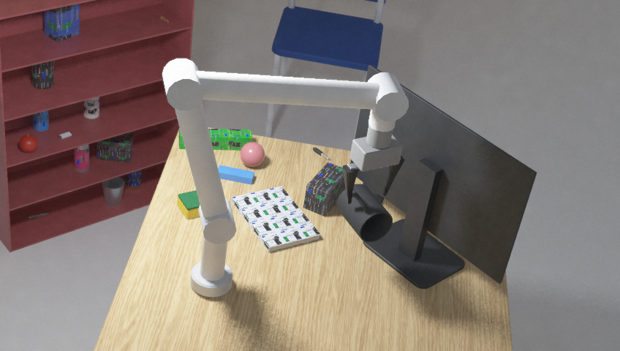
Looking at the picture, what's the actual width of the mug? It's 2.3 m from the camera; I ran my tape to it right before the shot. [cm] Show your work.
Depth = 230.0 cm (given)
Edge pixels: (350, 224), (378, 201)
Size in pixels = sqrt((378 - 350)**2 + (224 - 201)**2) = 36 px
Focal length ~ 1010 px
Actual size = depth * size in pixels / focal length = 230.0 * 36 / 1010 = 8.2 cm
